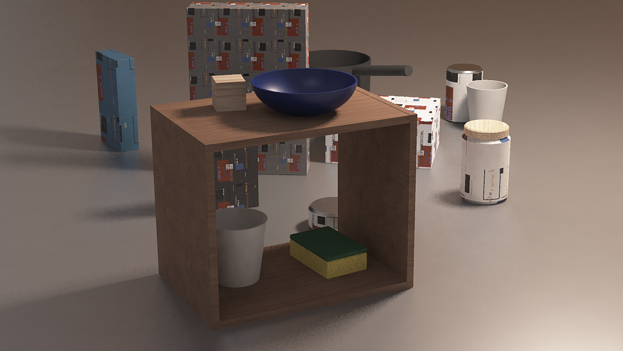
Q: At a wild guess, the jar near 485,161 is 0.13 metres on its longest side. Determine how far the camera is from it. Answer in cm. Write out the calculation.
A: Physical size ≈ 14.0 cm
Opposite edges: (483, 203), (486, 119)
Size in pixels = sqrt((486 - 483)^2 + (203 - 119)^2) = 84 px
Focal length ≈ 1160 px
Depth = focal length * physical size / size in pixels = 1160 * 14.0 / 84 = 193.3 cm
